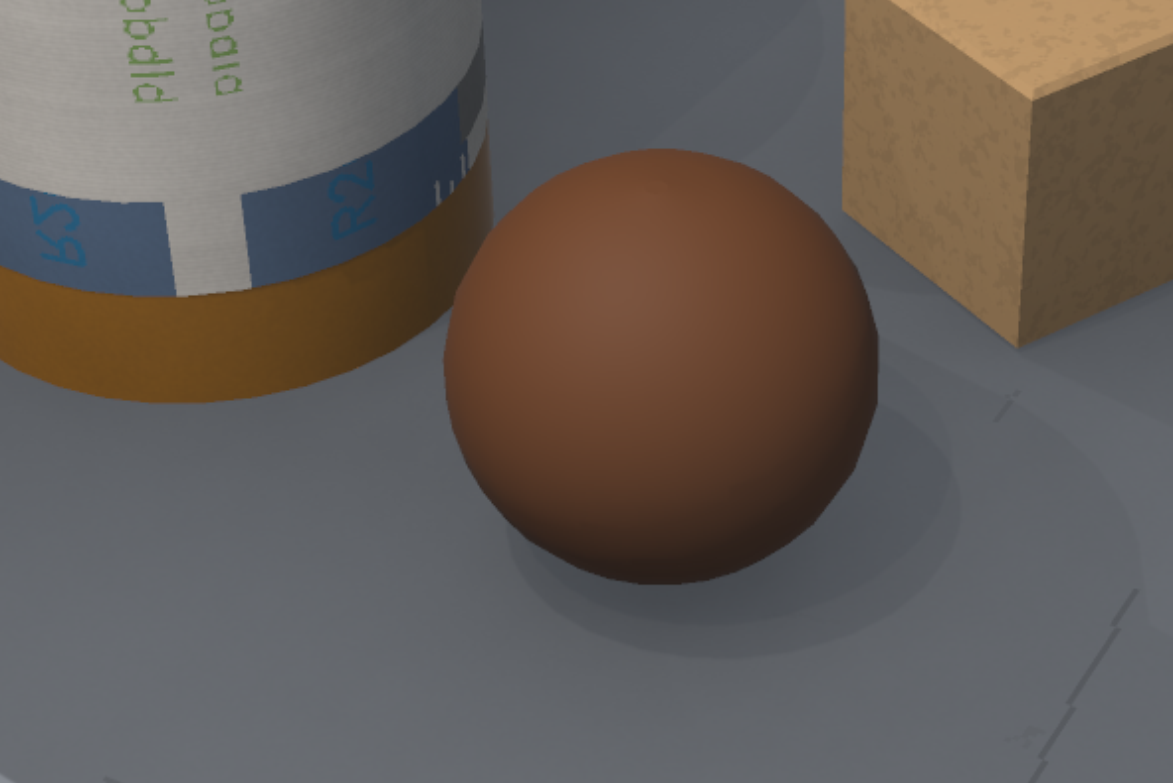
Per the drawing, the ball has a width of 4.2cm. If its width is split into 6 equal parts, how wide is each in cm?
0.7cm
